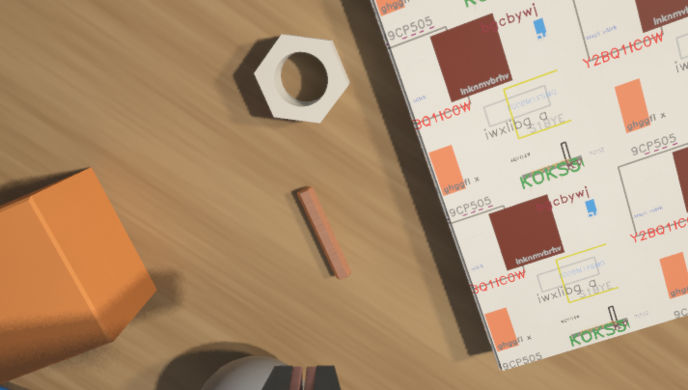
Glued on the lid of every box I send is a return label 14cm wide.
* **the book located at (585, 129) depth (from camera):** 18cm
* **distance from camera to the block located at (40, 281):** 17cm
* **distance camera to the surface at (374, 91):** 19cm
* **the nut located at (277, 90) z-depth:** 18cm
